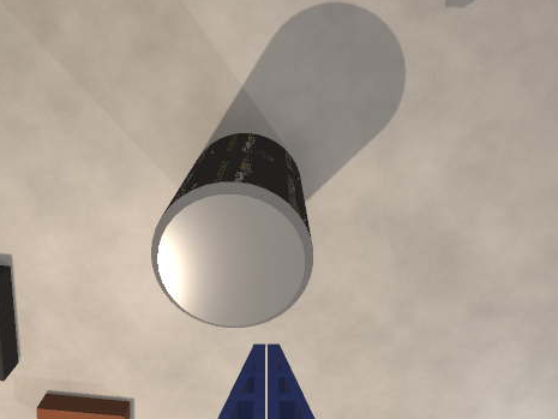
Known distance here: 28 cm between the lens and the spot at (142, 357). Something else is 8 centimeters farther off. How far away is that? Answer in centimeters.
That comes to 36 centimeters.

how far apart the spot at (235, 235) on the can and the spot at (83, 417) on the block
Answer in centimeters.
20 centimeters

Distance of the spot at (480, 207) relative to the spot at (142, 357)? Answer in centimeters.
Straight line: 21.5 centimeters.

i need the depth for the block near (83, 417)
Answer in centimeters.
It's 28.1 centimeters away.

